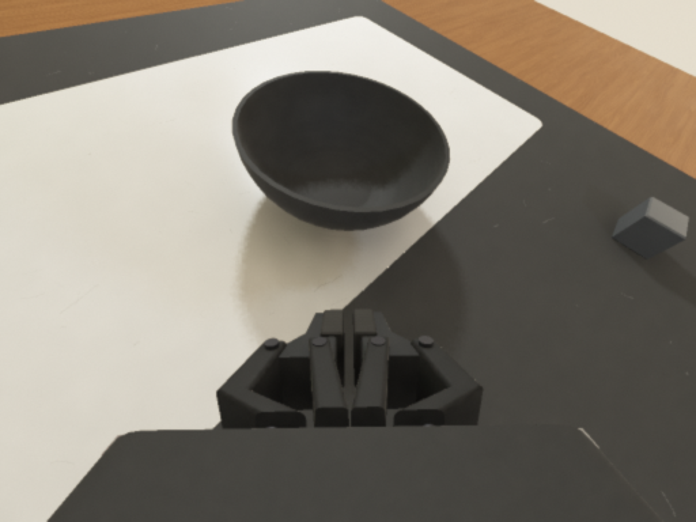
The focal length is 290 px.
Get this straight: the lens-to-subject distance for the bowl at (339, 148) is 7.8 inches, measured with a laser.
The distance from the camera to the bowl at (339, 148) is 7.8 inches.
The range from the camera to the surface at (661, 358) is 6.2 inches.
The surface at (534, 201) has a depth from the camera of 8.3 inches.
